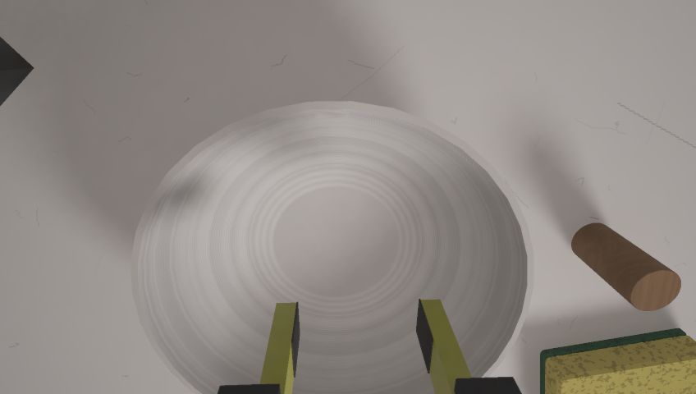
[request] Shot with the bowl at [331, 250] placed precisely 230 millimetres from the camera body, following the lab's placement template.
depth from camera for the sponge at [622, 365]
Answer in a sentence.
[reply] It's 245 millimetres away.
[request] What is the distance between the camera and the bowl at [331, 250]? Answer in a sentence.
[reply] The answer is 230 millimetres.
